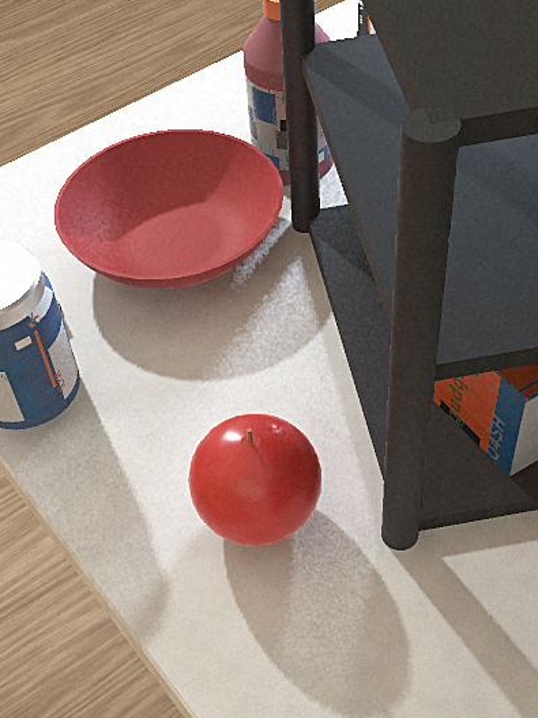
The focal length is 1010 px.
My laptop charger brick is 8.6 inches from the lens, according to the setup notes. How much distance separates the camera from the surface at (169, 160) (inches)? I'd estimate 30.6 inches.
